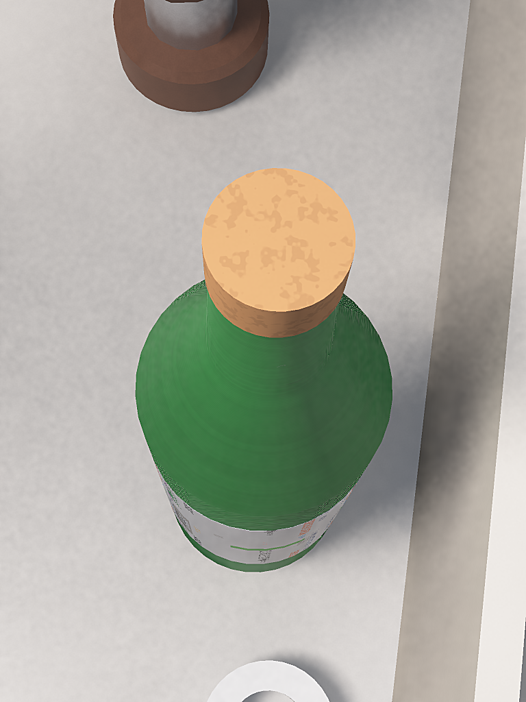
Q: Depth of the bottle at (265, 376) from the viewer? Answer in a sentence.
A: Its depth is about 0.254 m.
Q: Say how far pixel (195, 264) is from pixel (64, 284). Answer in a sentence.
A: The distance is about 0.064 m.
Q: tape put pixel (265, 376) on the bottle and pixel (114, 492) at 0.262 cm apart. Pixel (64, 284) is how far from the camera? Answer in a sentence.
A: Pixel (64, 284) sits about 0.528 m away.
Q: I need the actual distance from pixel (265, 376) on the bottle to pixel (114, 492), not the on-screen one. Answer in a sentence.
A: I think there's been a mix-up: it looks like 0.262 m, not 0.262 cm.
